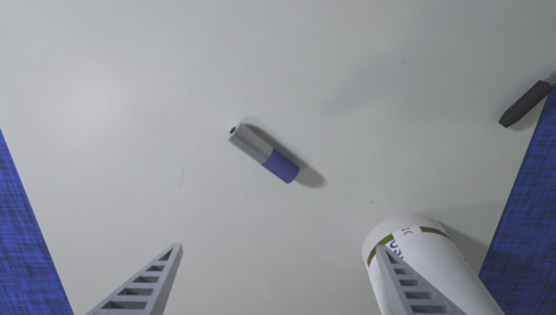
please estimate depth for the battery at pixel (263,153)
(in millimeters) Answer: approx. 209 millimeters
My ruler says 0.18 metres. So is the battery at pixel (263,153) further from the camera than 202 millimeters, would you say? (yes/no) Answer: no
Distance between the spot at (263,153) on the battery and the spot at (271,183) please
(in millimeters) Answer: approx. 29 millimeters
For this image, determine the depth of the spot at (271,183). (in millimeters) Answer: approx. 203 millimeters
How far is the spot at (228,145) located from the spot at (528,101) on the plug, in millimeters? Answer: approx. 161 millimeters
